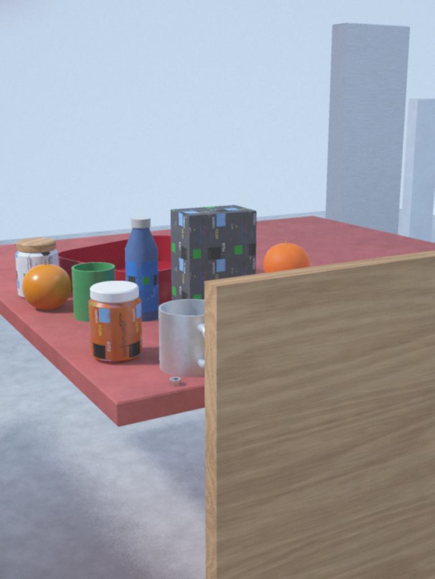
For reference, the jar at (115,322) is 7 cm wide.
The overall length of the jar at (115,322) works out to 11 cm.
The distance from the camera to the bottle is 120 cm.
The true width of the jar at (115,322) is 7 cm.
